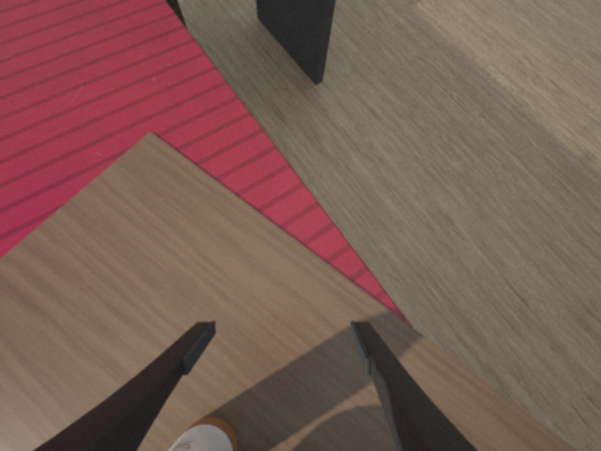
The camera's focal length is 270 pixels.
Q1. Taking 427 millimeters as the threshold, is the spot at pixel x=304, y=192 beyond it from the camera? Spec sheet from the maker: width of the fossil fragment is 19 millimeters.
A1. no

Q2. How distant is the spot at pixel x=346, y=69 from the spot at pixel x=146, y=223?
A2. around 1469 millimeters

